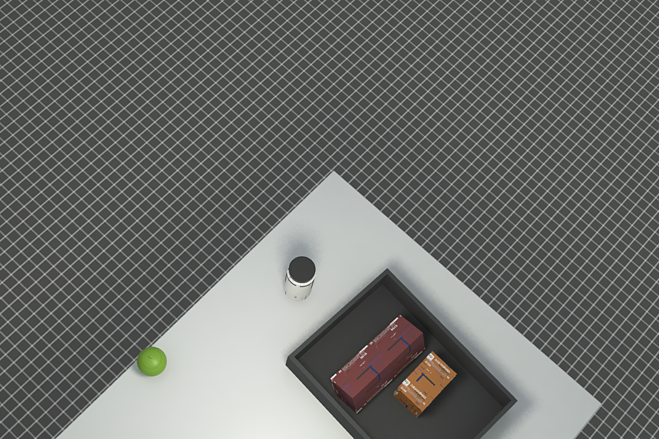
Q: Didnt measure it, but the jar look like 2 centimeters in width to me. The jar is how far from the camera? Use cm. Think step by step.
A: Physical size ≈ 5.9 cm
Edge pixels: (286, 275), (313, 282)
Apparent size = sqrt((313 - 286)^2 + (282 - 275)^2) = 28 px
Focal length ≈ 1030 px
Distance from the camera = focal length * physical size / apparent size = 1030 * 5.9 / 28 = 217.0 cm
